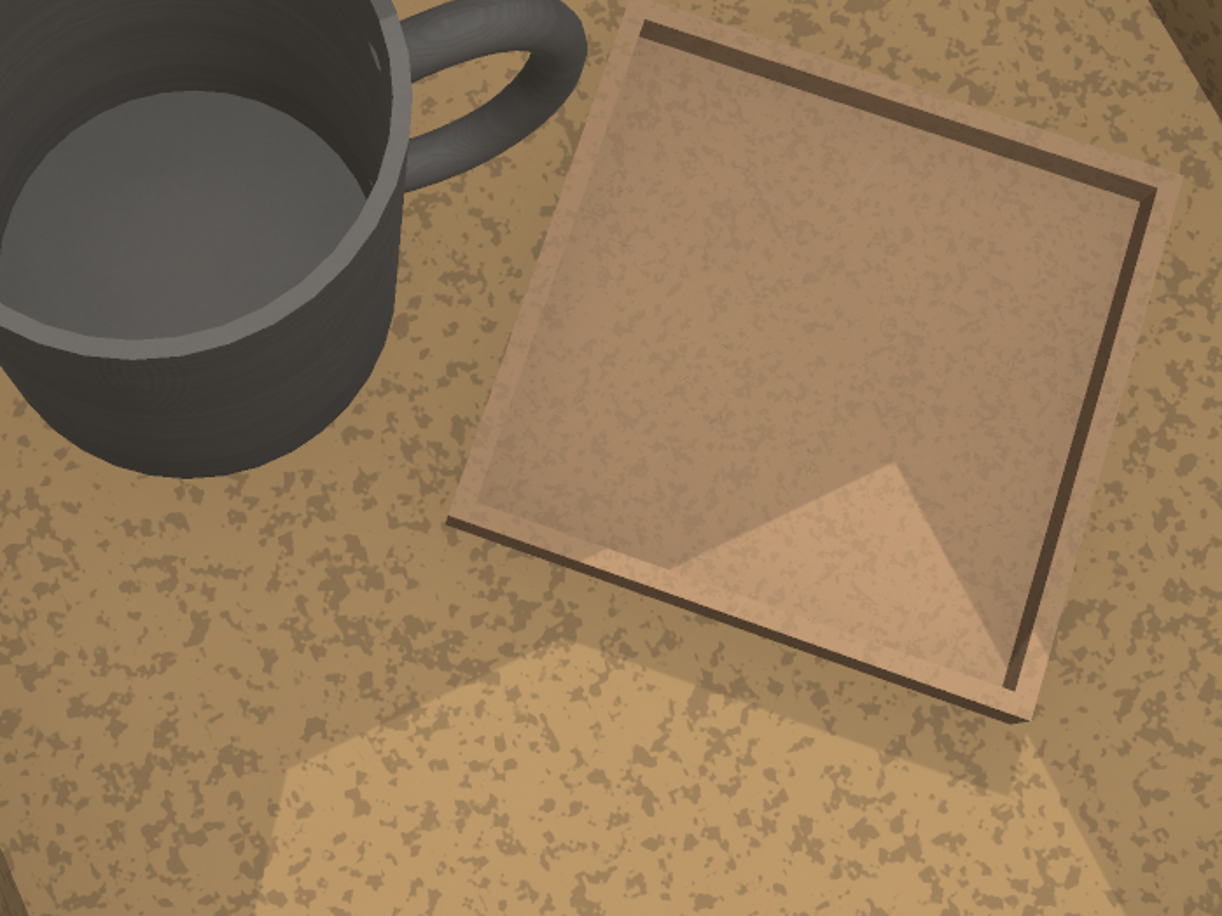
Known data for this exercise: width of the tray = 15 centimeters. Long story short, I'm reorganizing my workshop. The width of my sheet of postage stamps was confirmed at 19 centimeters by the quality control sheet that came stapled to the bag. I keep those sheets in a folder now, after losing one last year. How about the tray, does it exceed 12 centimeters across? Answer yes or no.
yes
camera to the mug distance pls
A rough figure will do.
approximately 52 centimeters
